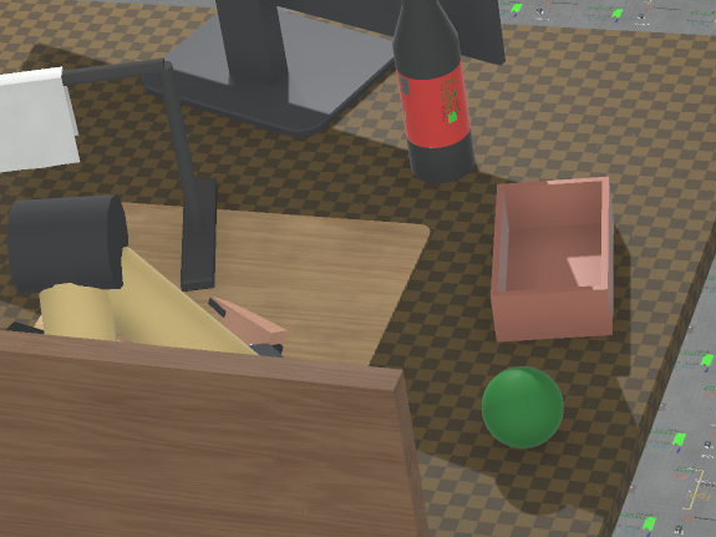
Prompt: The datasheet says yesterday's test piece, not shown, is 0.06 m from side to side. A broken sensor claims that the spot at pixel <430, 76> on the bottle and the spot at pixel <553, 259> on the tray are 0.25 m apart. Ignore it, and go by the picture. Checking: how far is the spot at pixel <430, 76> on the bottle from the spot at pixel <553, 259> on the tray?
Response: 0.2 m

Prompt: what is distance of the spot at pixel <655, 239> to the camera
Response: 2.7 m

